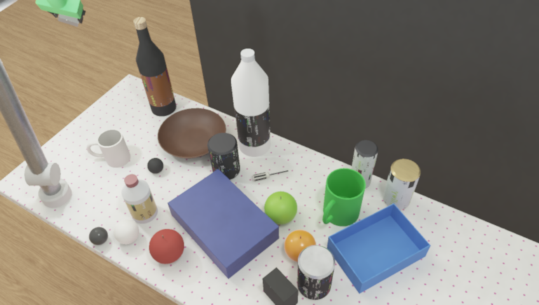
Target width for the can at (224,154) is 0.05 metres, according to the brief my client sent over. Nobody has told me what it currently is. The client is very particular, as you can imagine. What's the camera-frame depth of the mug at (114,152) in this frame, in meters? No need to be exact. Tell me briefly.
Looks like 1.18 metres.

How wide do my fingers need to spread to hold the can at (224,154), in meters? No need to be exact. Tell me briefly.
Looks like 0.07 metres.

